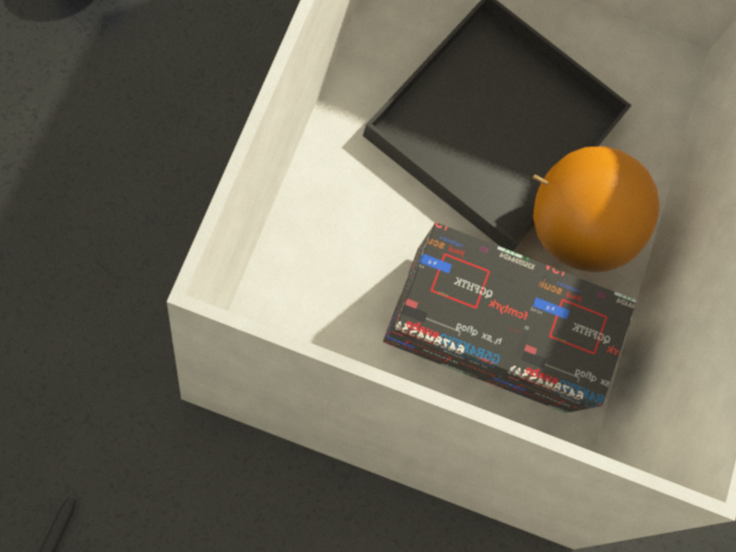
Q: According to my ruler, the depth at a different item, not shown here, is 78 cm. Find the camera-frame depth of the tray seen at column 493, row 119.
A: Around 74.7 cm.
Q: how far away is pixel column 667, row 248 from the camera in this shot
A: Around 70 cm.
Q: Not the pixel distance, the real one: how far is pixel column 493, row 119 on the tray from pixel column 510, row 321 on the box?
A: Around 18.1 cm.
